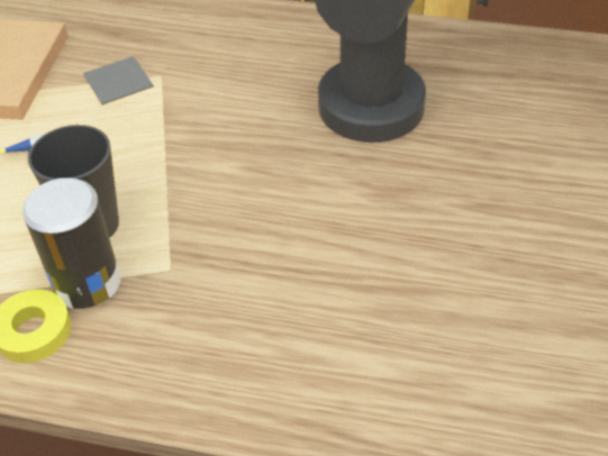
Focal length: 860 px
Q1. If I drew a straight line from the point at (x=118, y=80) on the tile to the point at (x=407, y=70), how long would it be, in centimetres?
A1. approximately 36 centimetres

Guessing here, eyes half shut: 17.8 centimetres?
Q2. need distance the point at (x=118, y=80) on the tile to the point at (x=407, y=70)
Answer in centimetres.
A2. approximately 36 centimetres

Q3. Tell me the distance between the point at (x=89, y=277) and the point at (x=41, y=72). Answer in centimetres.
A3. approximately 37.5 centimetres

